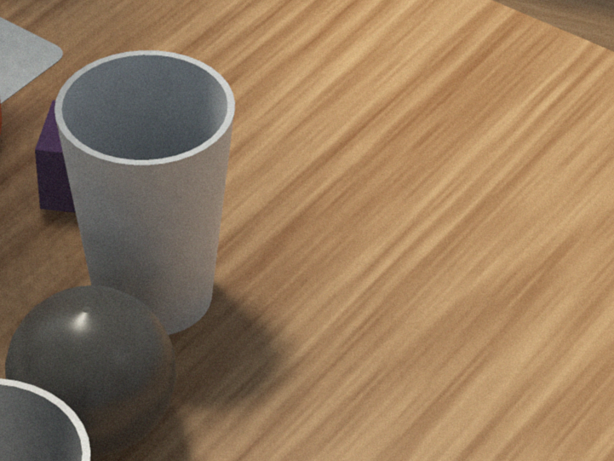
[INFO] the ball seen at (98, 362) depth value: 96.4 cm
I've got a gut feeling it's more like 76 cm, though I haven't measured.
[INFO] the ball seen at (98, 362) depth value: 96.4 cm
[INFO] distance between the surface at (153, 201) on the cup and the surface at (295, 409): 11.4 cm
